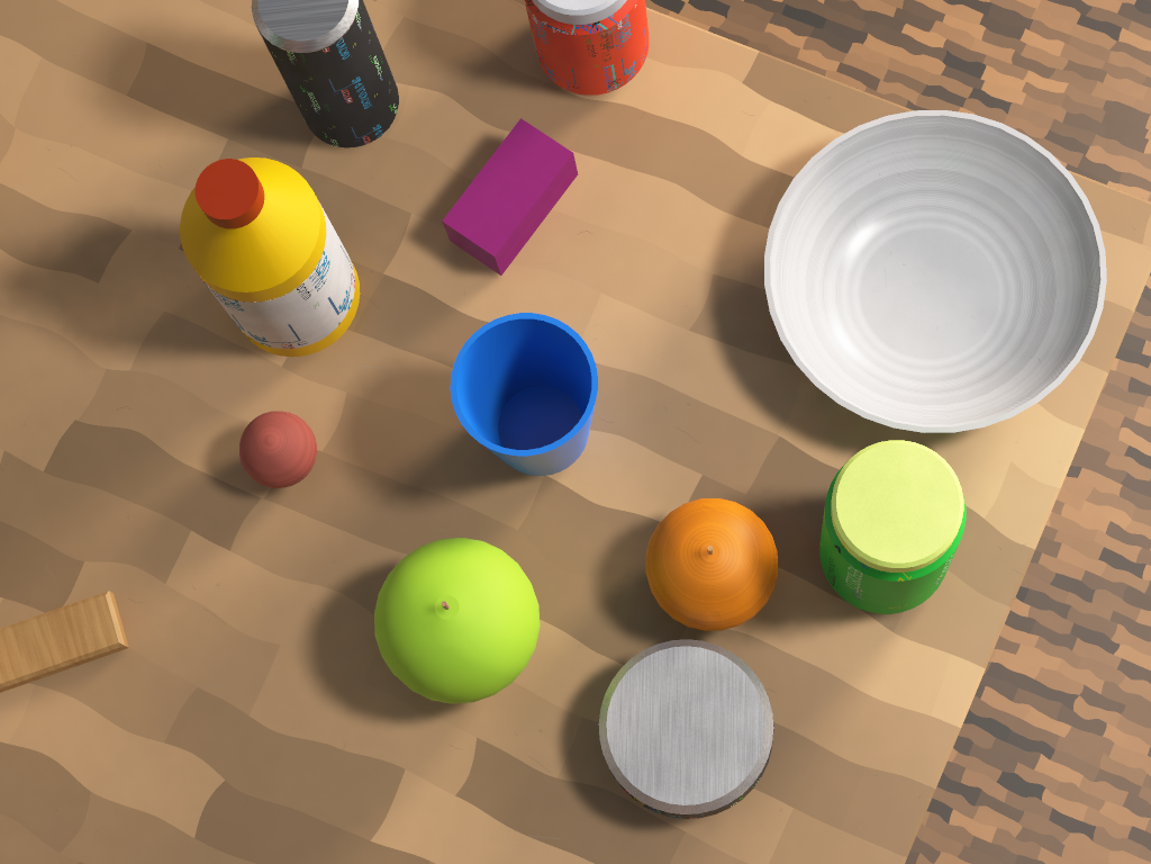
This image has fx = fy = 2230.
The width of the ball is 39 mm.
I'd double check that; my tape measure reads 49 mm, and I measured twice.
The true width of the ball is 49 mm.
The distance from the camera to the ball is 1433 mm.
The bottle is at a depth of 1349 mm.
